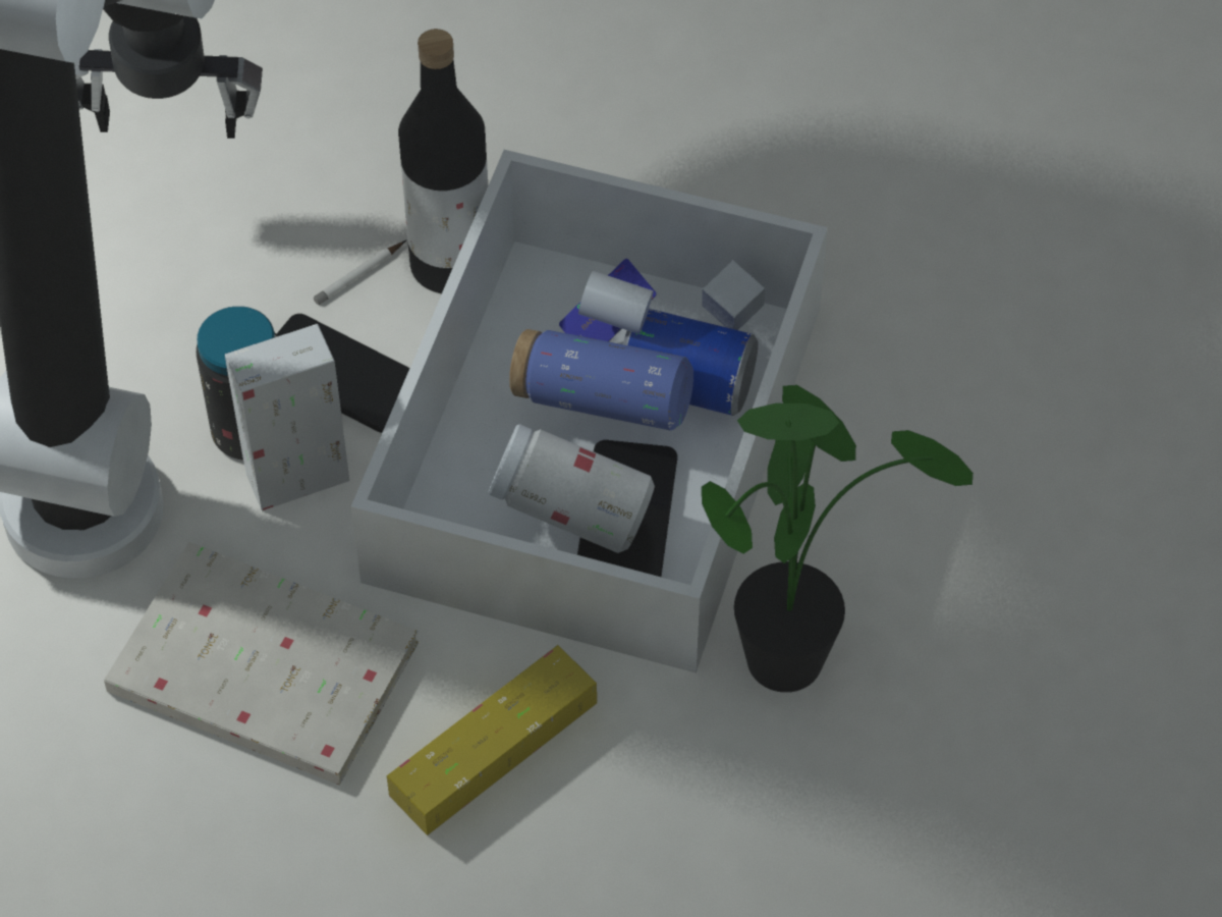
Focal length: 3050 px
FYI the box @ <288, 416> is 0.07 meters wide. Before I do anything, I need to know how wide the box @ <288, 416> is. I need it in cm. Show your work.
Actual span = 7.0 cm (from the question)
No estimate is needed, so the answer is 7.0 cm.
